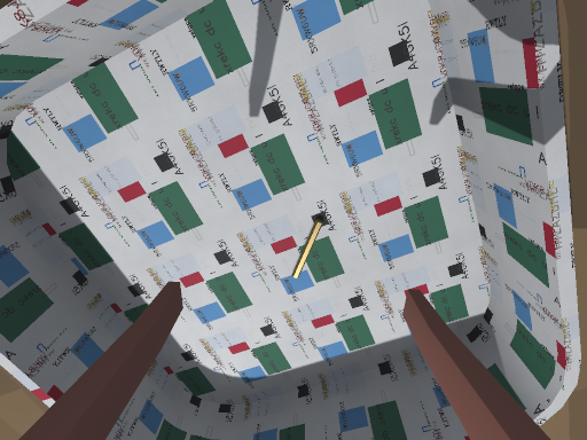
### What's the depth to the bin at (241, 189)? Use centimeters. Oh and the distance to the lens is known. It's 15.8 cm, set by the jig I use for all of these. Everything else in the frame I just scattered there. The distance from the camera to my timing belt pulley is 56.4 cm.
15.8 cm

